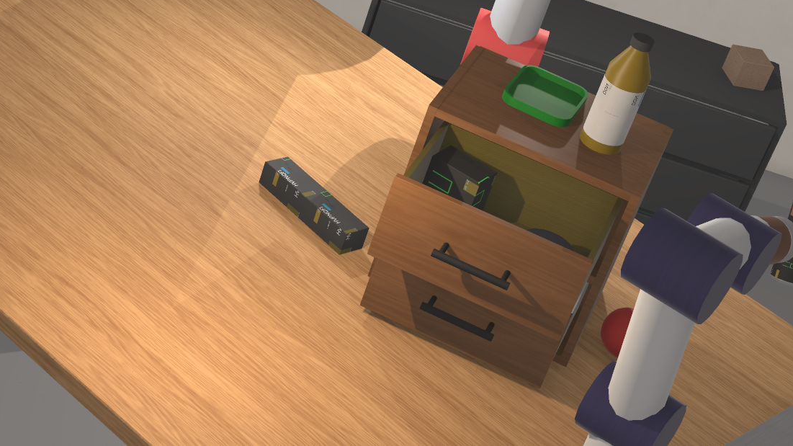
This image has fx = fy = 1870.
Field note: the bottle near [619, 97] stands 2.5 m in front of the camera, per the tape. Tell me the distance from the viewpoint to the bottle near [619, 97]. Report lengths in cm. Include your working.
Depth = 250.0 cm (given)
No estimate is needed, so the answer is 250.0 cm.
